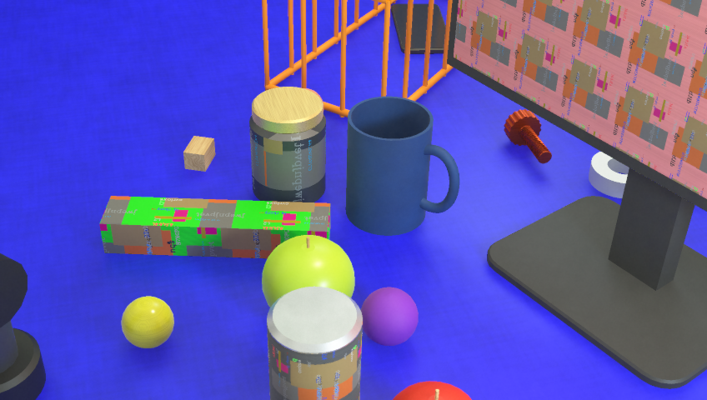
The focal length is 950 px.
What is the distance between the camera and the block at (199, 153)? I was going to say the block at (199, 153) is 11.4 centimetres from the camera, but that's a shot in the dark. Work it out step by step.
True span ≈ 3.5 cm
Endpoints: (183, 151), (214, 155)
Span in pixels = √((214 - 183)² + (155 - 151)²) = 31 px
Depth = focal length · true span / span in pixels = 950 · 3.5 / 31 = 107.3 cm
